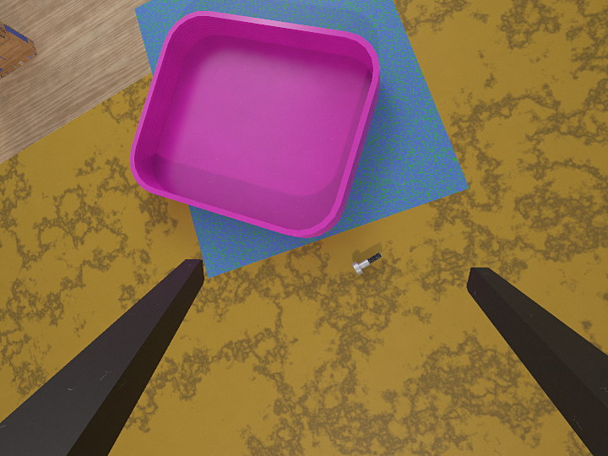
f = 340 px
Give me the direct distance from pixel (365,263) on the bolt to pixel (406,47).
Around 25.6 centimetres.
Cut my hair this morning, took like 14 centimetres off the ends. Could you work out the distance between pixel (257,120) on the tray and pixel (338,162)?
Around 11.8 centimetres.
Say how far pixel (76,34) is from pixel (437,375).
Around 193.2 centimetres.
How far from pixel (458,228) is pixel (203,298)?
Around 31.3 centimetres.
